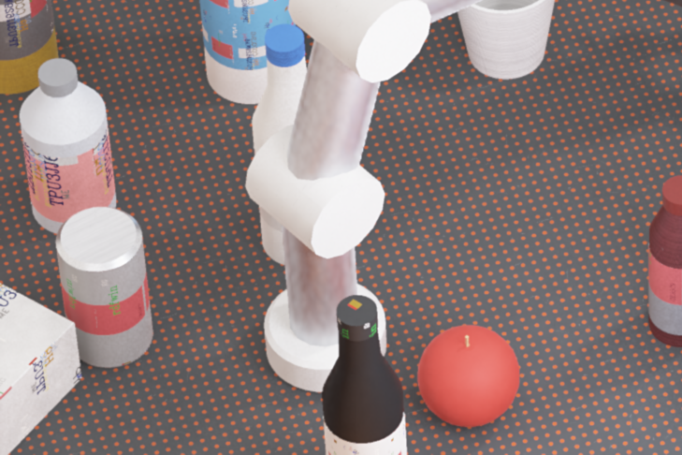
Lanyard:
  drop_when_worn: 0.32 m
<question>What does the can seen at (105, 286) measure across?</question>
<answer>0.07 m</answer>
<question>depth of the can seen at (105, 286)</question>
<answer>3.68 m</answer>
